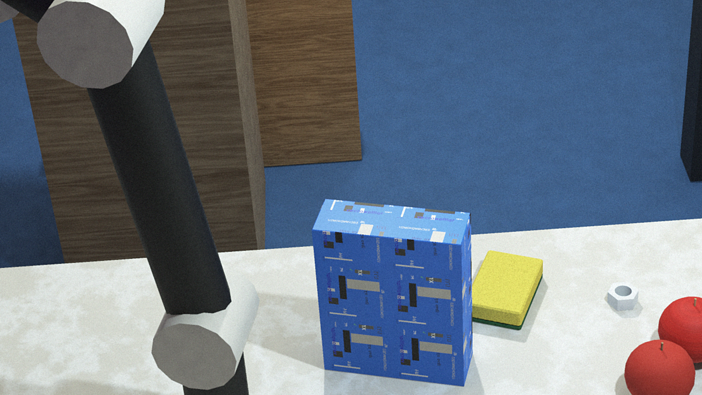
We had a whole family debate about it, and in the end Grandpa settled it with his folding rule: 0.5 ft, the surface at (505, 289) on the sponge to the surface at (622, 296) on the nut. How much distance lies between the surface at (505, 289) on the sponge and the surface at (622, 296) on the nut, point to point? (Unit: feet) 0.5
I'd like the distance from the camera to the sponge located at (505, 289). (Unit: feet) 6.2
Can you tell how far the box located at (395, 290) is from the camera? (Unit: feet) 5.7
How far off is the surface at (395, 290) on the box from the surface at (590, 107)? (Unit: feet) 6
